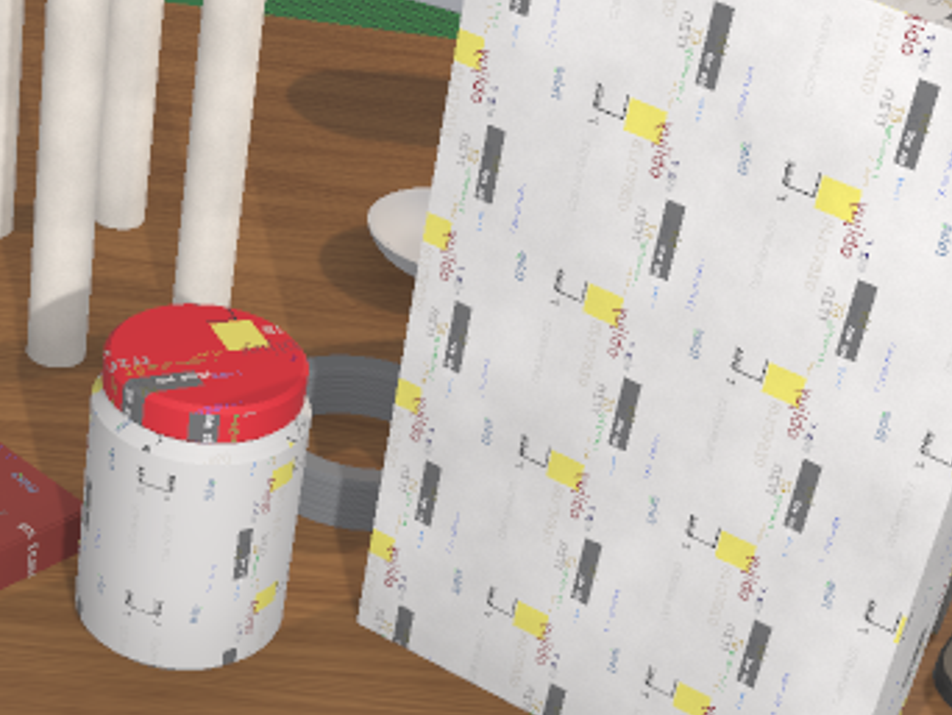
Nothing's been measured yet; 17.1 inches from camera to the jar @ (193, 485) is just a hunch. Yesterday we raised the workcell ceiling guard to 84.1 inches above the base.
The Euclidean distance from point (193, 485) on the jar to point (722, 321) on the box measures 7.3 inches.
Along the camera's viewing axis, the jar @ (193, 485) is 28.4 inches out.
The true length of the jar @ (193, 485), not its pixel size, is 5.1 inches.
